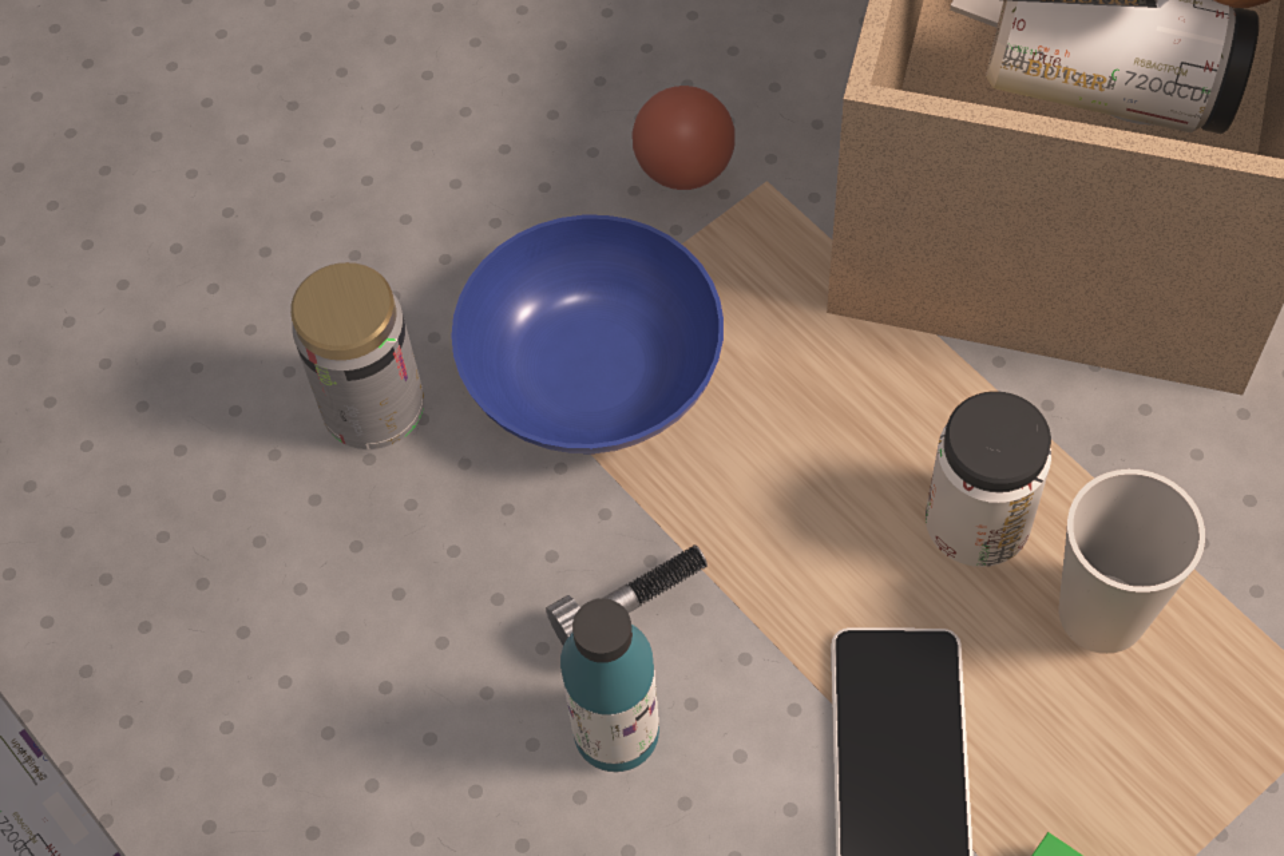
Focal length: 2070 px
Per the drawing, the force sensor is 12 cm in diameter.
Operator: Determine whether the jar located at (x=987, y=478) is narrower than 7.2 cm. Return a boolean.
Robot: True
